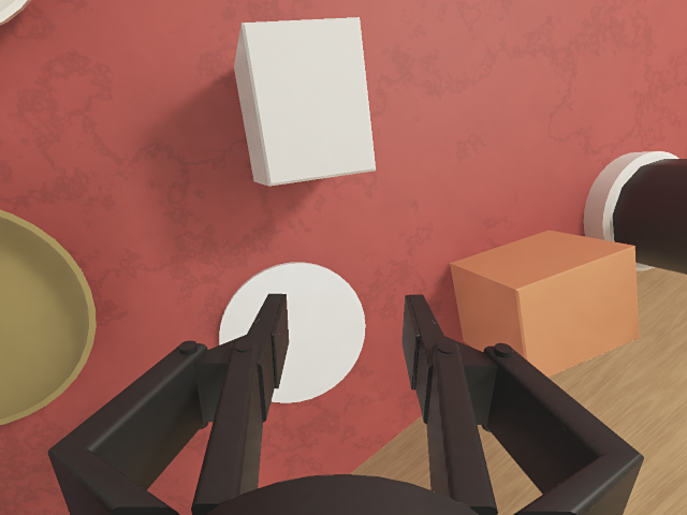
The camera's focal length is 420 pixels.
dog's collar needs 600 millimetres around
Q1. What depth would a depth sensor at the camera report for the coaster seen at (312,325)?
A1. The coaster seen at (312,325) sits about 270 millimetres away.

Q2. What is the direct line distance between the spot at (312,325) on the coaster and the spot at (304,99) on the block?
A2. 147 millimetres or so.

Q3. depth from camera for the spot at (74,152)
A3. 217 millimetres from the camera.

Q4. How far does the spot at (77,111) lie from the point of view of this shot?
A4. It's roughly 214 millimetres from the lens.

